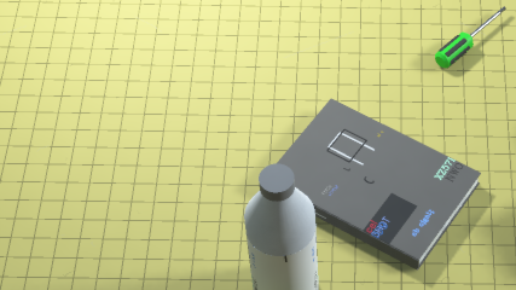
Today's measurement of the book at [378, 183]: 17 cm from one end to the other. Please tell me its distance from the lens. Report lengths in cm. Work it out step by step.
Actual size = 17.0 cm (given)
Endpoints: (295, 140), (451, 222)
Size in pixels = √((451 - 295)² + (222 - 140)²) = 176 px
Focal length ≈ 1270 px
Depth = focal length · actual size / size in pixels = 1270 · 17.0 / 176 = 122.7 cm
